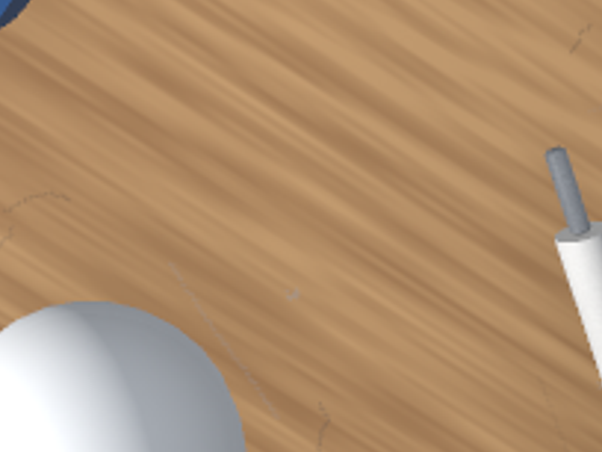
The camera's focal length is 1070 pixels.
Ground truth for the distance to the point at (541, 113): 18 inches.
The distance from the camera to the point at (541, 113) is 18 inches.
